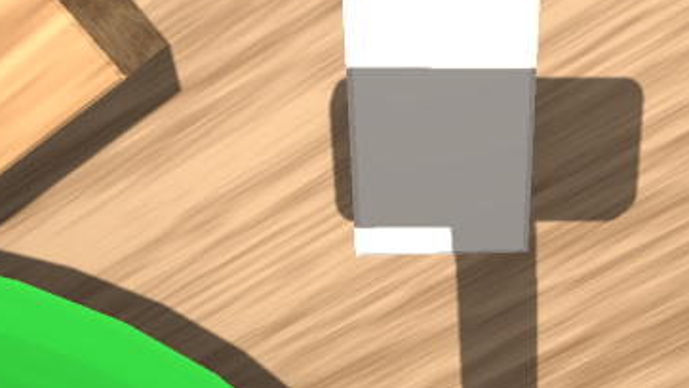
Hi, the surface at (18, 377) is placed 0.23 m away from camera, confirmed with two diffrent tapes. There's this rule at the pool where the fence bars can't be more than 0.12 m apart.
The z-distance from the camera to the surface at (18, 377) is 0.23 m.
